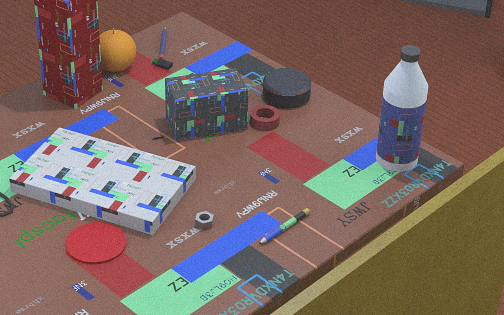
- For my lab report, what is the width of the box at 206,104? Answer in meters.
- 0.14 metres
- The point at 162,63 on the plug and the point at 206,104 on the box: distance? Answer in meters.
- 0.23 metres
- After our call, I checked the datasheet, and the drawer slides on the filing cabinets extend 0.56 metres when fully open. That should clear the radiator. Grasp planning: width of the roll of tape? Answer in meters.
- 0.05 metres
